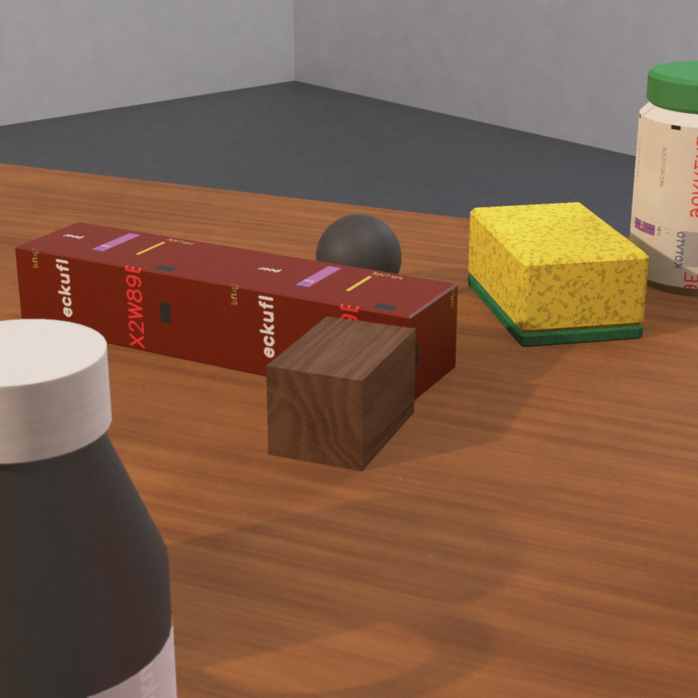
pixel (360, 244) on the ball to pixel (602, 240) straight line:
11 centimetres
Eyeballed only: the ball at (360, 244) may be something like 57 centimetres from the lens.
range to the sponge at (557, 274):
58 centimetres
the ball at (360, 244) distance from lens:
62 centimetres
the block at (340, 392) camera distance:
47 centimetres
